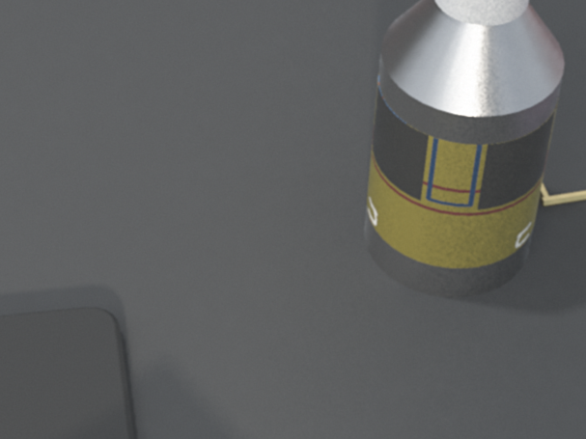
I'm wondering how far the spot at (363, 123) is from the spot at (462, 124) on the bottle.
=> around 0.12 metres
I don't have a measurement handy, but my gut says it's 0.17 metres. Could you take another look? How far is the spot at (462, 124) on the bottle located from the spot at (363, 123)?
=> around 0.12 metres
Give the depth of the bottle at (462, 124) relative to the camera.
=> around 0.54 metres
